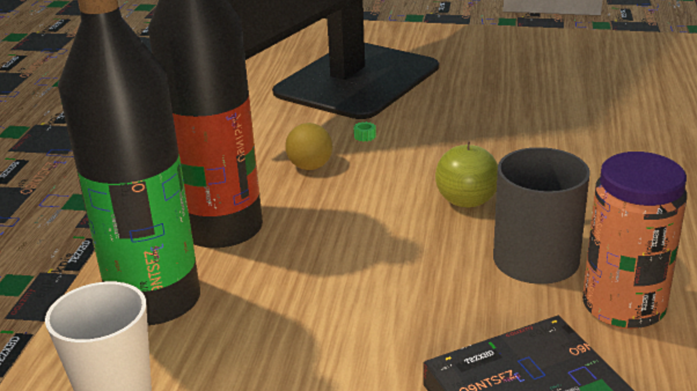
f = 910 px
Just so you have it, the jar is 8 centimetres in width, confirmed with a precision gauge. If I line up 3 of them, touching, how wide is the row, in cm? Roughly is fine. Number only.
24
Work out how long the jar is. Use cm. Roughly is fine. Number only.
17
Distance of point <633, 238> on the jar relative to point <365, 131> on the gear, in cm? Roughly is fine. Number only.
48
